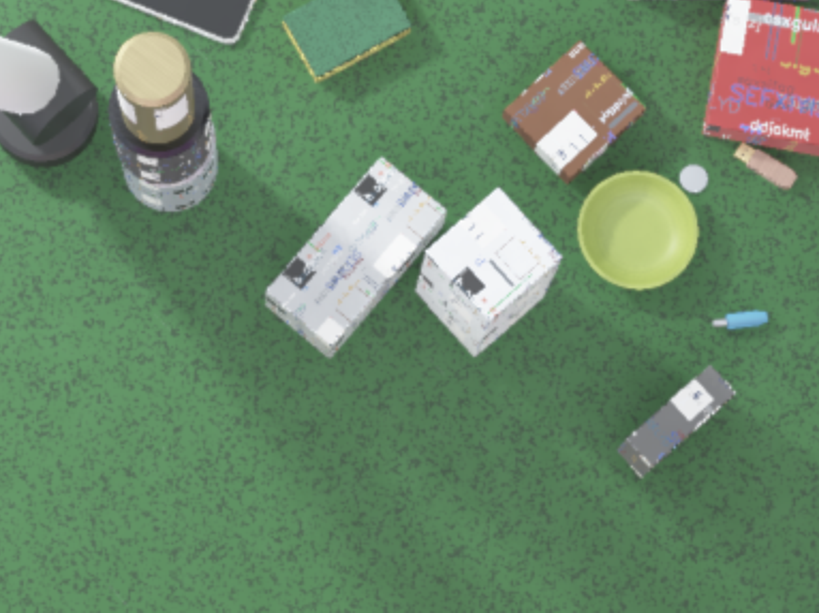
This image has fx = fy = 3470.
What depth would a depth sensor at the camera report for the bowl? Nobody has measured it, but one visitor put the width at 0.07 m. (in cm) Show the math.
True span ≈ 9.1 cm
Edge pixels: (578, 229), (696, 229)
Span in pixels = 696 - 578 = 118 px
Distance from the camera = focal length * true span / span in pixels = 3470 * 9.1 / 118 = 267.6 cm
